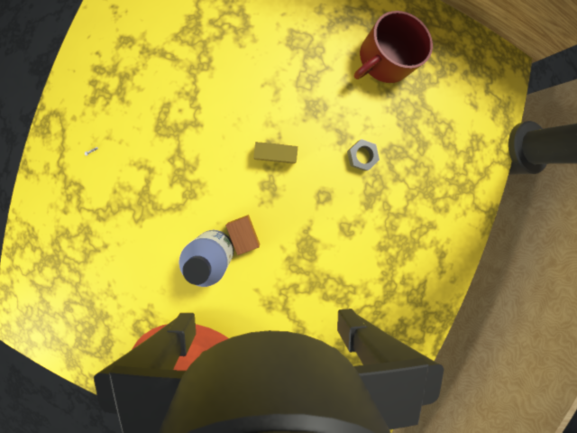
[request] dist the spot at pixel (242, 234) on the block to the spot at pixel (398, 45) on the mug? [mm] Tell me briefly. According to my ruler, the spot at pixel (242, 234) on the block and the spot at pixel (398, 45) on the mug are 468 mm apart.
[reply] Using the given value, 468 mm.
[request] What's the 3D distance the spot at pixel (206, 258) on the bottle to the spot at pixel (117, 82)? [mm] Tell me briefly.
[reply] I get 397 mm.
